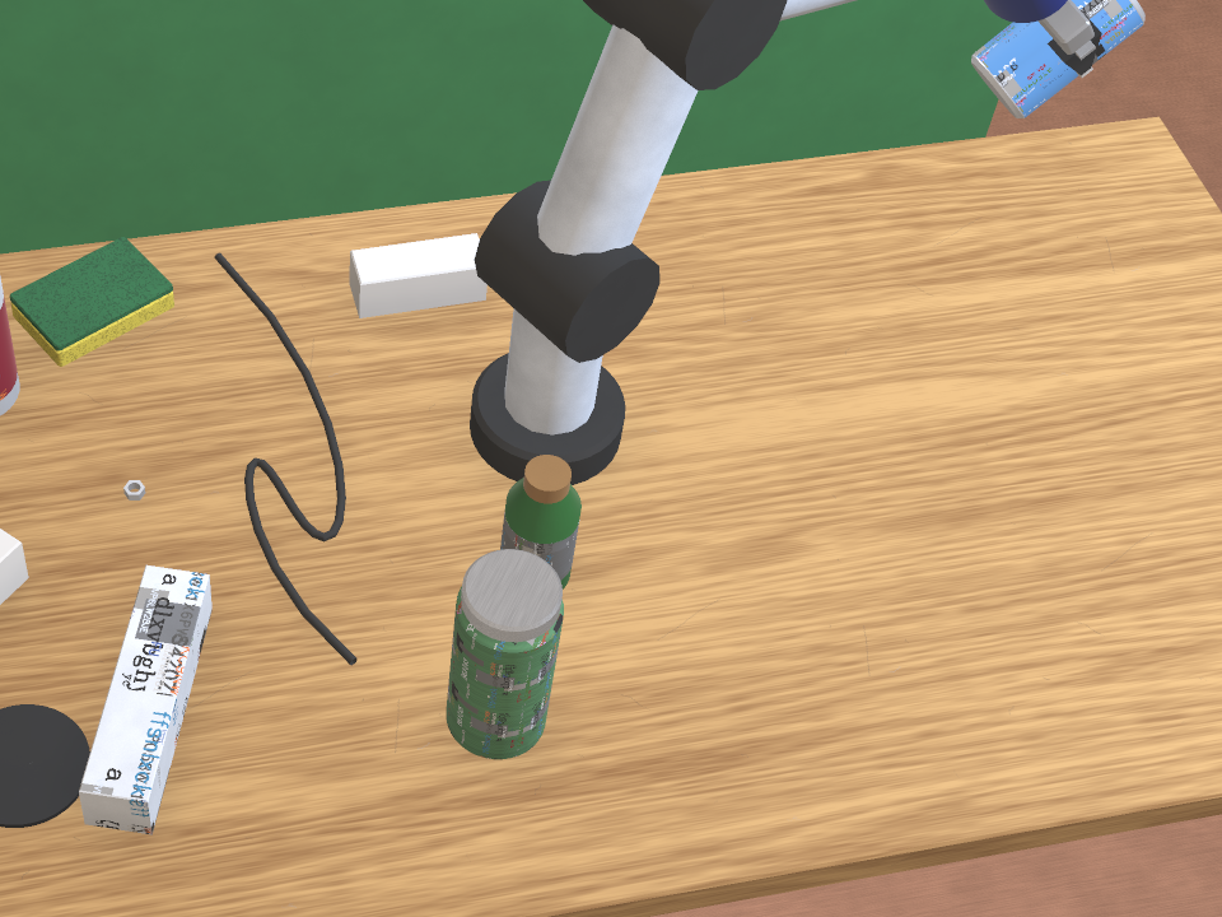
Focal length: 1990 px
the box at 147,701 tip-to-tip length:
0.6 feet
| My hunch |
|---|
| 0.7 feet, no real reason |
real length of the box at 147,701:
0.6 feet
